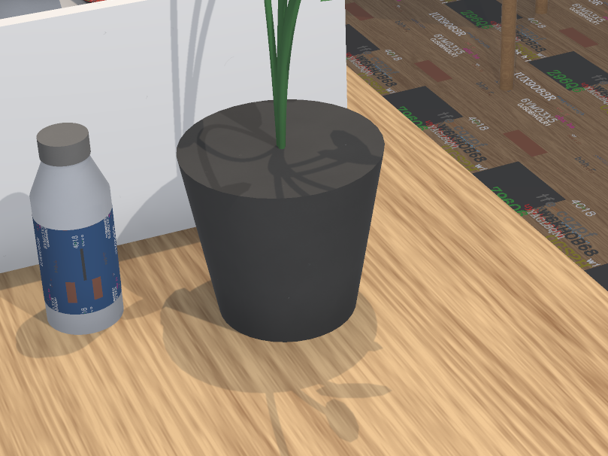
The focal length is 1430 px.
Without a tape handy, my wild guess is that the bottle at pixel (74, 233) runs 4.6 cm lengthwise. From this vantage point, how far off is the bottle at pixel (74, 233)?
The z-distance from the camera to the bottle at pixel (74, 233) is 83.5 cm.
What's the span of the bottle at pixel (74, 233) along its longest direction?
Along its longest axis, the bottle at pixel (74, 233) measures 13.1 cm.
